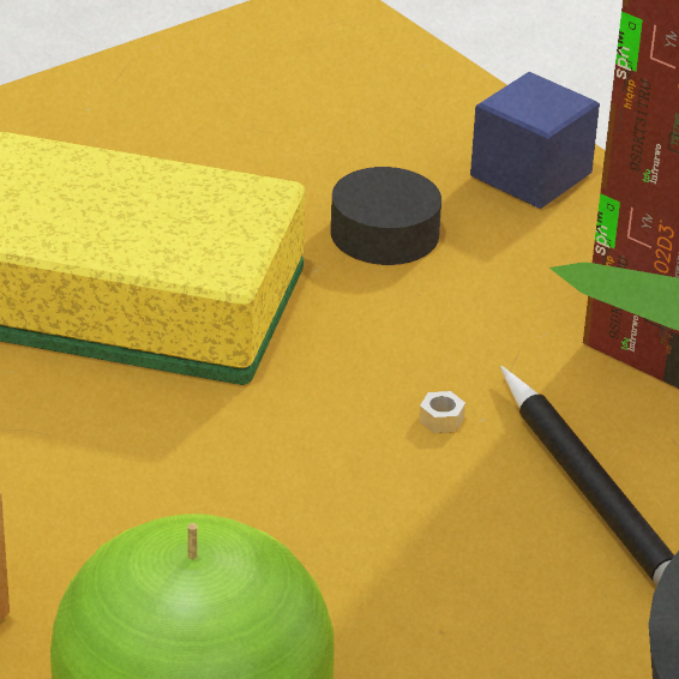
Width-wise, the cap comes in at 0.04 meters.
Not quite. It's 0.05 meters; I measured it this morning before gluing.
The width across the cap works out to 0.05 meters.
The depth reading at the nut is 1.1 meters.
